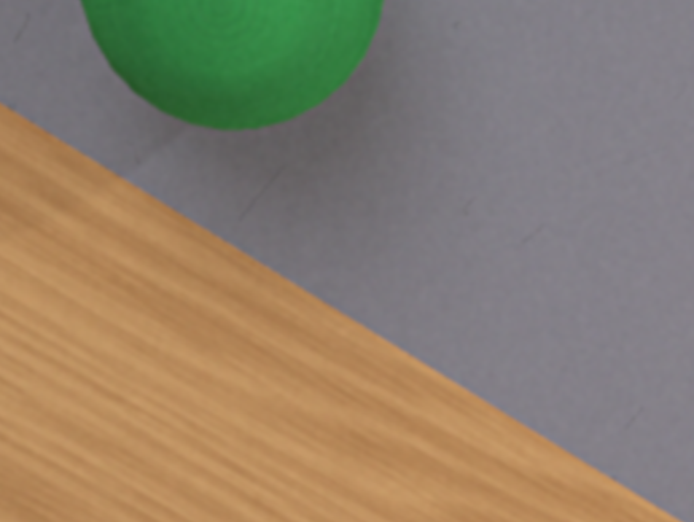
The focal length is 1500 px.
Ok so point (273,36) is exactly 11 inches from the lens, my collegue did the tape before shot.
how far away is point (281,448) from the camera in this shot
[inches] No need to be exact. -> 15 inches
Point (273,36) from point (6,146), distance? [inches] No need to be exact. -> 4 inches
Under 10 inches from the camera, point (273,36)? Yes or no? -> no
